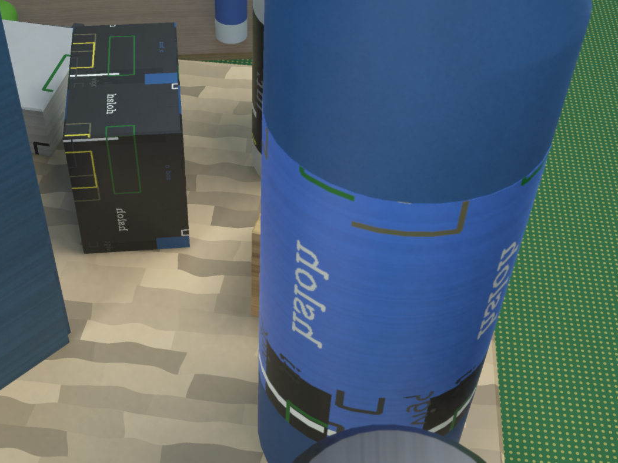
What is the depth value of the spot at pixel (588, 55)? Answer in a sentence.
In camera coordinates, the spot at pixel (588, 55) has a depth of 171 cm.
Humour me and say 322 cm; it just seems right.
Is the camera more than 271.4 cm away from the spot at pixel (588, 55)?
No.
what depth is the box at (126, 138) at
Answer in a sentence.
The z-distance from the camera to the box at (126, 138) is 35.3 cm.
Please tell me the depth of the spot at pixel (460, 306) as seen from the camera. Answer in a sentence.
The distance between the lens and the spot at pixel (460, 306) is 24 cm.
